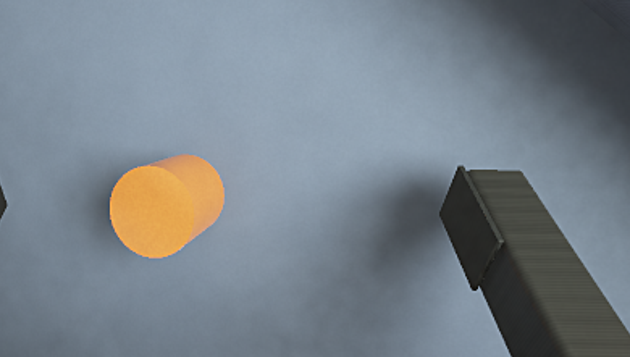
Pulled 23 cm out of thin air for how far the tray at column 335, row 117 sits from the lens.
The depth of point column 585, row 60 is 13 cm.
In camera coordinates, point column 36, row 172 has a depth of 16 cm.
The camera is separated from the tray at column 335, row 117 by 14 cm.
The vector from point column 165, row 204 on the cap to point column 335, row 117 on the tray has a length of 5 cm.
